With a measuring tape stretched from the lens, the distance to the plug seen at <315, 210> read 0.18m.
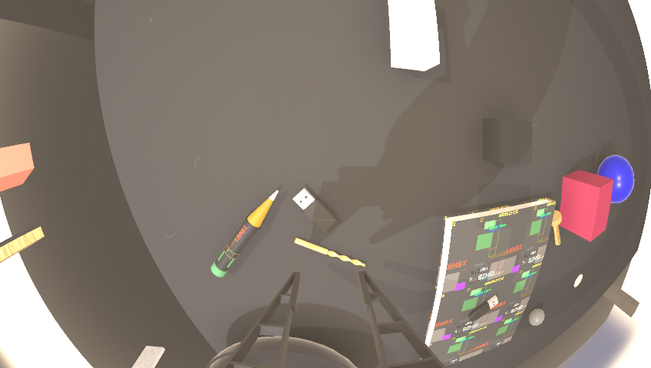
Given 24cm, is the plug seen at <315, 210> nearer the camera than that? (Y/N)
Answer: Y
